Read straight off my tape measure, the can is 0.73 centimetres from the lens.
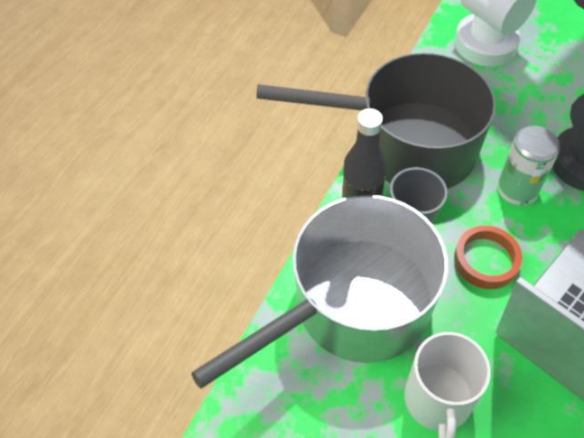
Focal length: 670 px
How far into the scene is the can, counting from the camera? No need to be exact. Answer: I think there's been a mix-up: it looks like 97 centimetres, not 0.73 centimetres.
